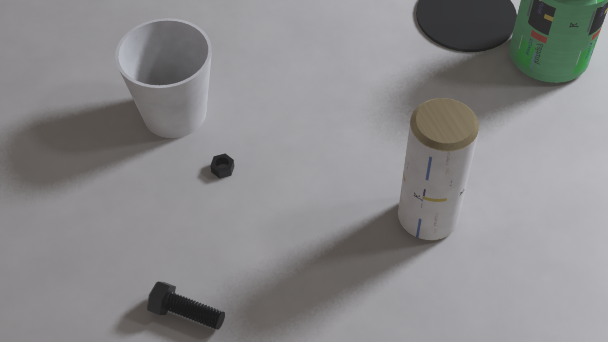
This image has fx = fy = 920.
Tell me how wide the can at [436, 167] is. approx. 0.051 m
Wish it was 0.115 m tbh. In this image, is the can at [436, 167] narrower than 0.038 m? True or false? false
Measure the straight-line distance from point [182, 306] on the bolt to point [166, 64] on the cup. approx. 0.253 m
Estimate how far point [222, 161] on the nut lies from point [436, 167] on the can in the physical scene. approx. 0.224 m
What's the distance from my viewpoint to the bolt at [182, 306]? approx. 0.742 m
